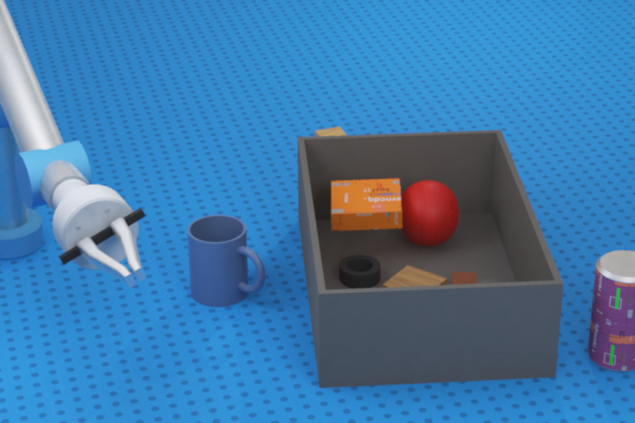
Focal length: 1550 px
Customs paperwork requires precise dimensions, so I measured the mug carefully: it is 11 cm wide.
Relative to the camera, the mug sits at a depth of 226 cm.
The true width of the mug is 11 cm.
